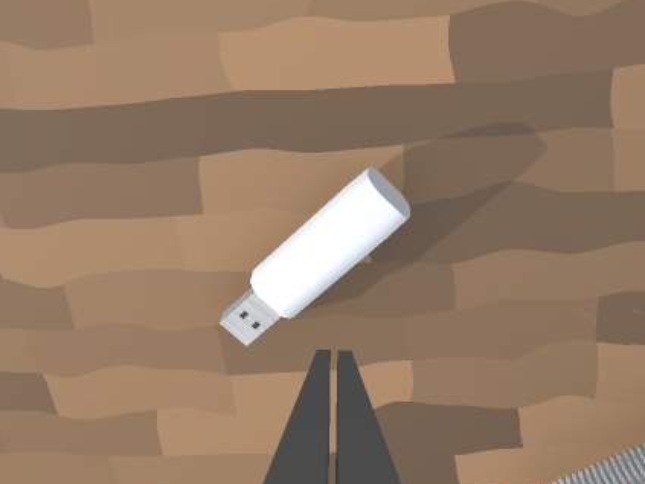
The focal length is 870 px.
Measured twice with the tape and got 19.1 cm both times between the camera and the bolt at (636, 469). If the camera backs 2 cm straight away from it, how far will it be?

It works out to 21.1 cm.

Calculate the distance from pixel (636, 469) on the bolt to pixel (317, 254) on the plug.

Straight line: 8.7 cm.

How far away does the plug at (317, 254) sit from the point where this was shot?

17.6 cm.

